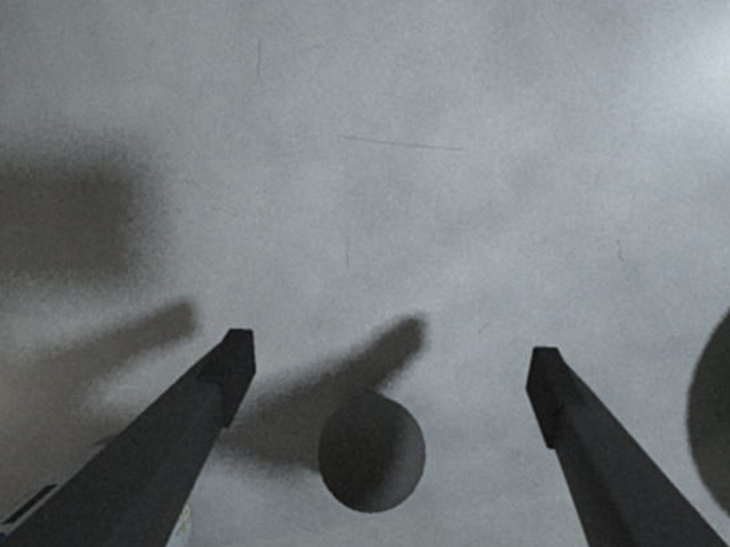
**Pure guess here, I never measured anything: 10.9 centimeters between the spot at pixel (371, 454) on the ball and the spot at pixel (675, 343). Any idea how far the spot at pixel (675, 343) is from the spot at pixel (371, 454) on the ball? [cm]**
12 centimeters.

